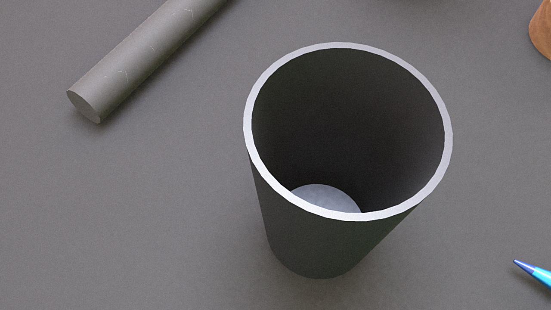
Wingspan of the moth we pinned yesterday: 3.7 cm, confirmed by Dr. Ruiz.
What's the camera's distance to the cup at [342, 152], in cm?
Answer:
about 29 cm
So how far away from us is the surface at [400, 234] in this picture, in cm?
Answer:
about 31 cm
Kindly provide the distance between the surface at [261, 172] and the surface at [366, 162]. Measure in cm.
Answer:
about 9 cm
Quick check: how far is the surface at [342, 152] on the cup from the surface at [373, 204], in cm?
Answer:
about 3 cm
